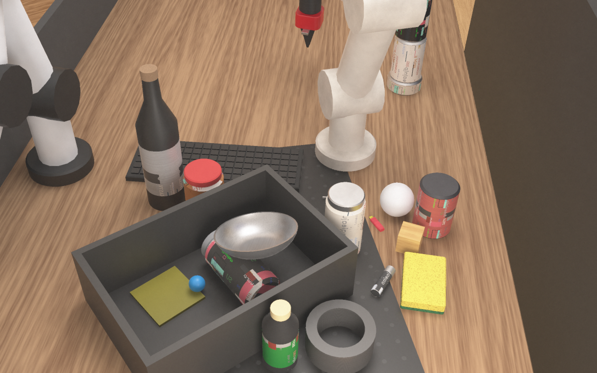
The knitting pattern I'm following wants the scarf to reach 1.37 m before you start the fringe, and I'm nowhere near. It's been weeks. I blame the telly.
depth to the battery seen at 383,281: 1.15 m
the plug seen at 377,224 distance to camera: 1.27 m
